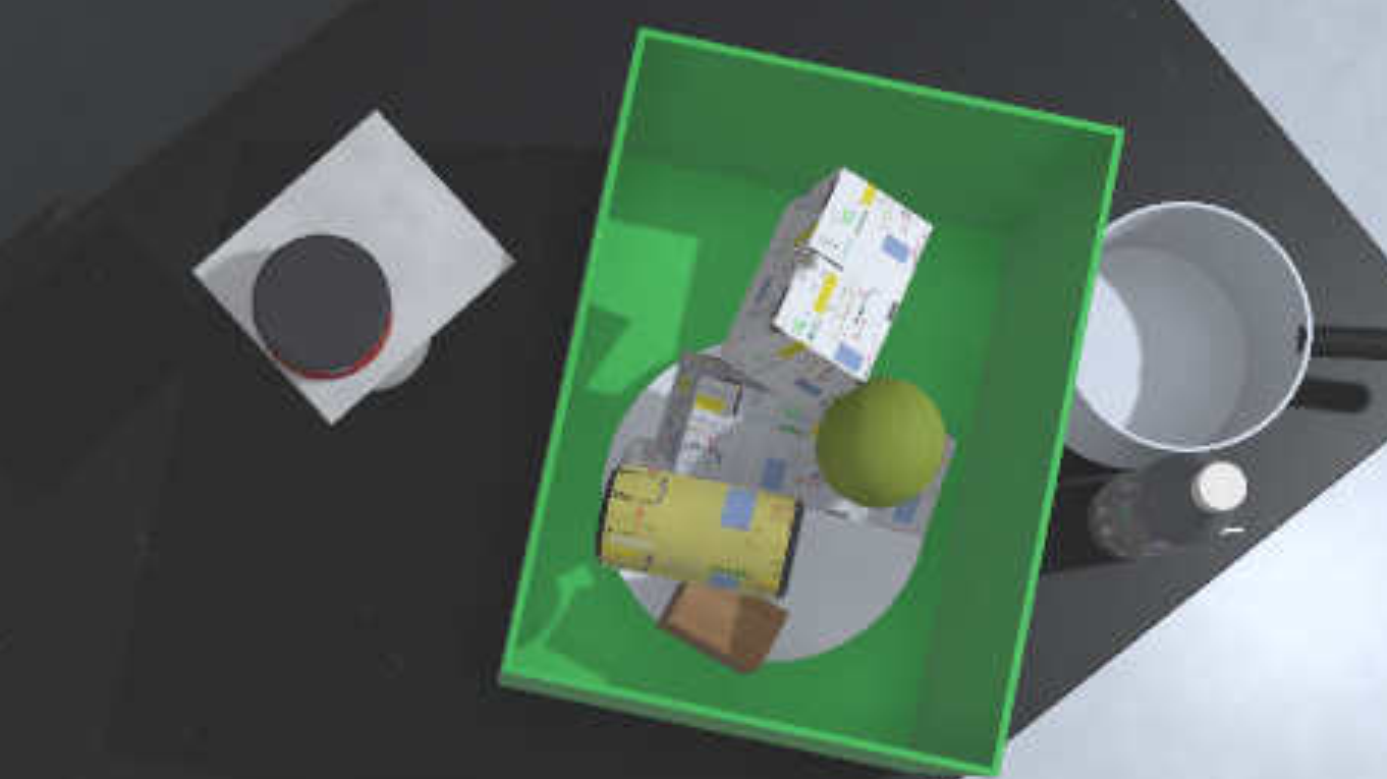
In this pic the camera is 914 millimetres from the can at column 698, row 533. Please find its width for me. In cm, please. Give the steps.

Depth: about 91.4 cm (your figure)
Edges: (687, 582), (708, 481)
Size in the image = sqrt((708 - 687)^2 + (582 - 481)^2) = 103 px
Focal length: about 1810 px
Actual size = depth * size in the image / focal length = 91.4 * 103 / 1810 = 5.2 cm
